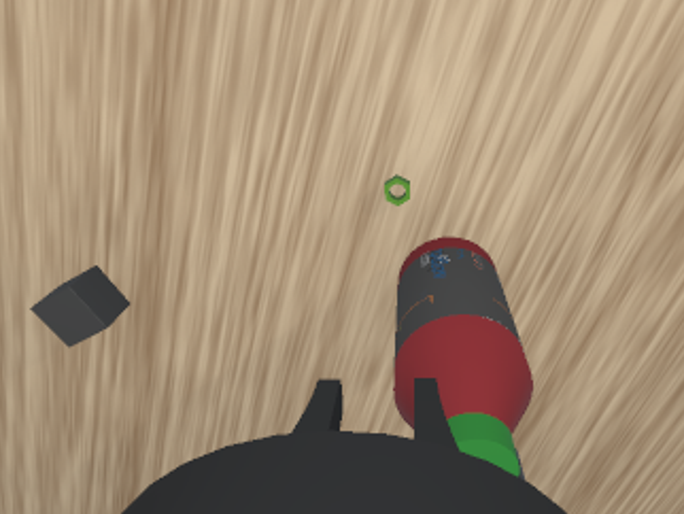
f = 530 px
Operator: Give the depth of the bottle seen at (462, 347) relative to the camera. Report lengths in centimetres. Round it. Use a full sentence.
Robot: The distance between the lens and the bottle seen at (462, 347) is 19 cm.
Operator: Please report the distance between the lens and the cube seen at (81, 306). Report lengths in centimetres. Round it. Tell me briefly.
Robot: The depth at the cube seen at (81, 306) is 30 cm.
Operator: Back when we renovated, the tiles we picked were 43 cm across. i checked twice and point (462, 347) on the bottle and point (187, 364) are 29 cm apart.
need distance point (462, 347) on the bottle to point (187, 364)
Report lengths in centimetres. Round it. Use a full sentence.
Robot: Going straight from point (462, 347) on the bottle to point (187, 364) covers 29 cm.
